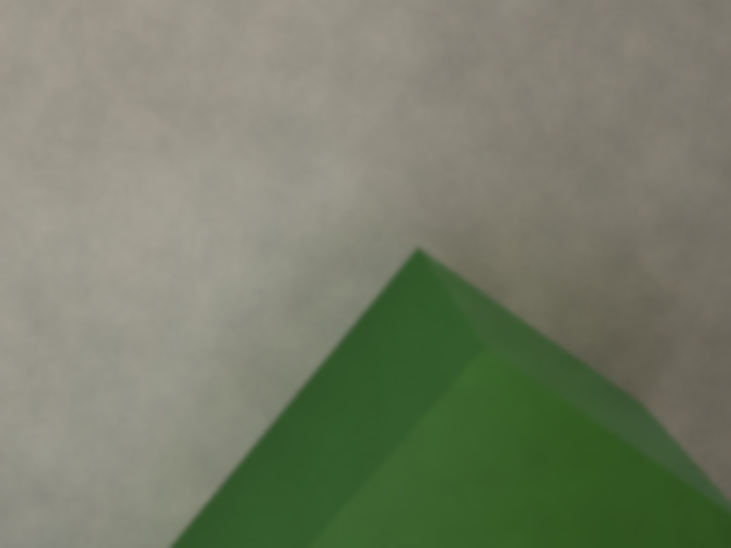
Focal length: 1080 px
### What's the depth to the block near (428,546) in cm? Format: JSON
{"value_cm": 14.4}

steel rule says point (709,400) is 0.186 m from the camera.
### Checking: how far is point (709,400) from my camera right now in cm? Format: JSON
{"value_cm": 18.6}

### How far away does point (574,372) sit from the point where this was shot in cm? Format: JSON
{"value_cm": 16.4}

